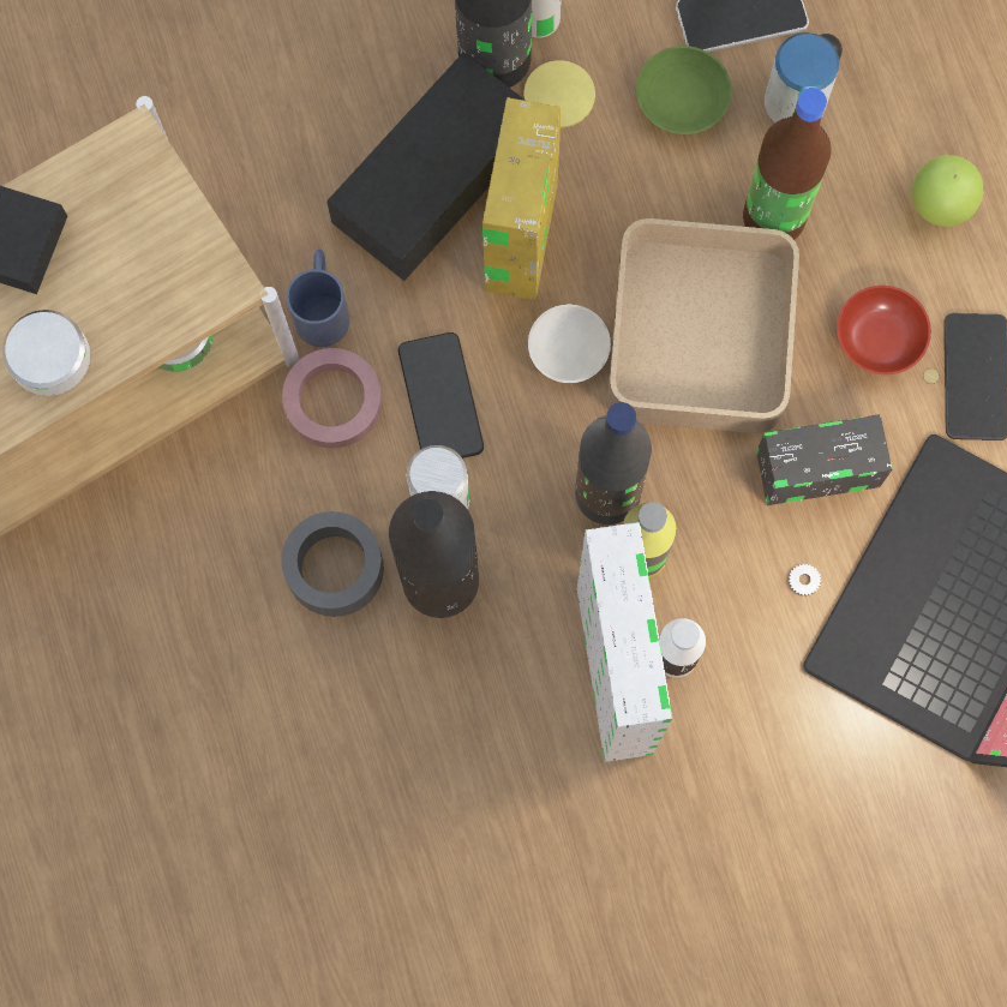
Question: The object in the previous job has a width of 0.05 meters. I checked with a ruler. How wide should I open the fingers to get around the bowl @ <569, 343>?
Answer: 0.09 meters

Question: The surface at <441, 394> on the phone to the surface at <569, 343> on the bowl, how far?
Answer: 0.16 meters

